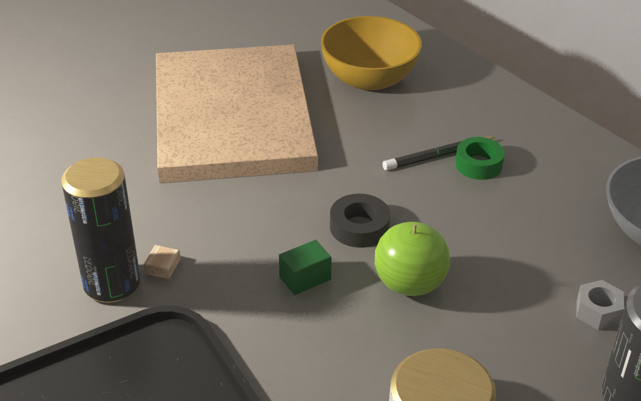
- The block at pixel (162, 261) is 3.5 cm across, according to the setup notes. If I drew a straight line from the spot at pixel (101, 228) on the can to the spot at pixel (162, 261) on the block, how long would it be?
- It comes to 11.8 cm.
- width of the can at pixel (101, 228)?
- 6.2 cm
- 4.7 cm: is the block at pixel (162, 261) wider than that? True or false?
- false
